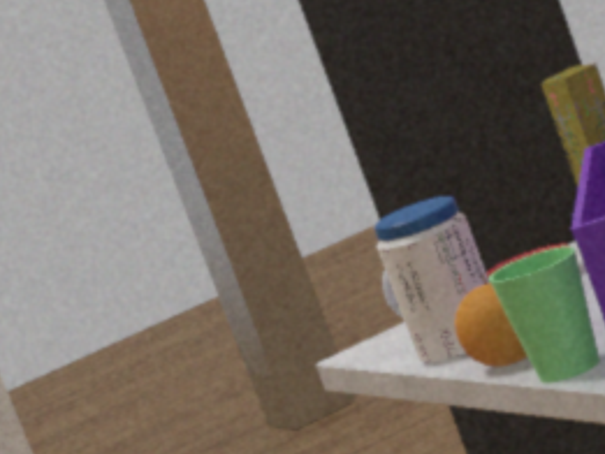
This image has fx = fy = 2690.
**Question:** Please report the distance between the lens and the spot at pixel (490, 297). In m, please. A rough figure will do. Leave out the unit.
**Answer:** 2.4

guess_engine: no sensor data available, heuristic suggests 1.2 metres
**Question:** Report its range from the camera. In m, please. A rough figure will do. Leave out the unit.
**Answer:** 2.4

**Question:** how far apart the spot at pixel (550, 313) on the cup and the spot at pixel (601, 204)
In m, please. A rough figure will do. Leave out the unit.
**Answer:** 0.3

